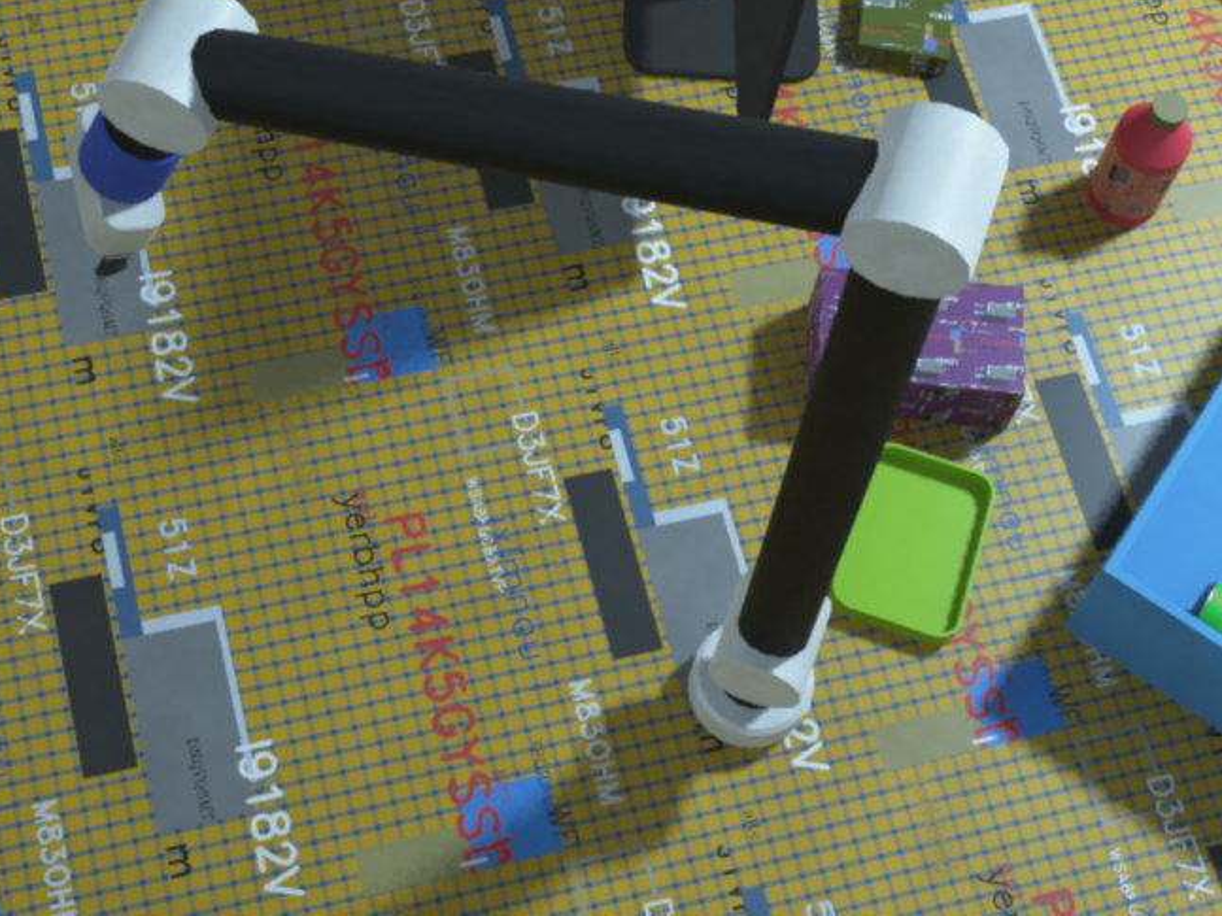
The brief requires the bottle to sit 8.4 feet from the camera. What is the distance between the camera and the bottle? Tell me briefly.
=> The camera is 7.1 feet from the bottle.
